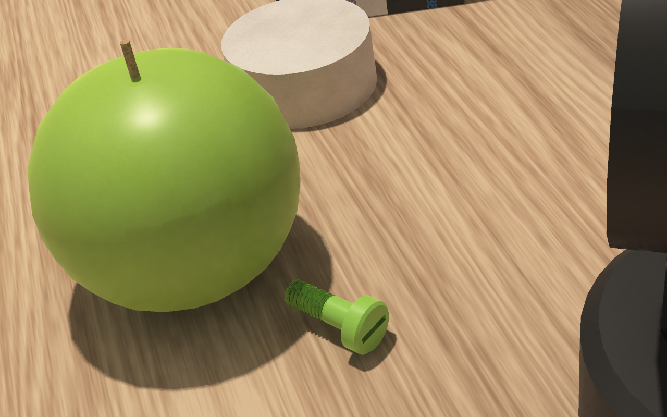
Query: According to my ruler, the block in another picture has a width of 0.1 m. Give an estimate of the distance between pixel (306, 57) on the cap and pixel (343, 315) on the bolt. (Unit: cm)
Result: 11.4 cm
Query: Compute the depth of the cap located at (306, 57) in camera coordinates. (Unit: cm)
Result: 35.5 cm
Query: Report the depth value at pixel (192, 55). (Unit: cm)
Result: 28.1 cm
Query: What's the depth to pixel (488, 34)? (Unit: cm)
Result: 39.4 cm
